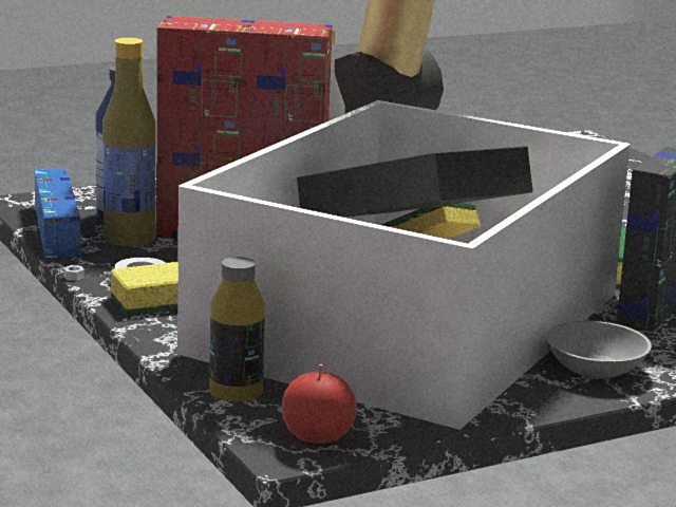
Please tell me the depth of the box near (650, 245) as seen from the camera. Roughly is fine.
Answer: It's about 1.6 m away.
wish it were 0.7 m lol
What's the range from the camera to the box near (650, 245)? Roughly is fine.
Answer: 1.6 m from the camera.
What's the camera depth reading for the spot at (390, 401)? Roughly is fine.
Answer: 1.5 m from the camera.
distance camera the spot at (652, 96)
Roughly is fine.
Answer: Estimated at 6.1 m.
